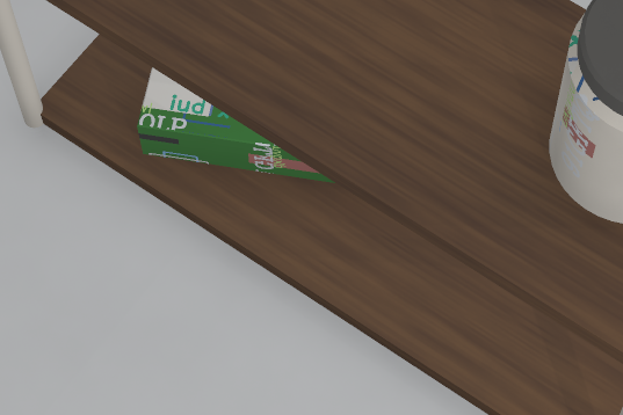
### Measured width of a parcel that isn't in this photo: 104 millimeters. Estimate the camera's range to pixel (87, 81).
1142 millimeters

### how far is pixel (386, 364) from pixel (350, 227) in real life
88 millimeters

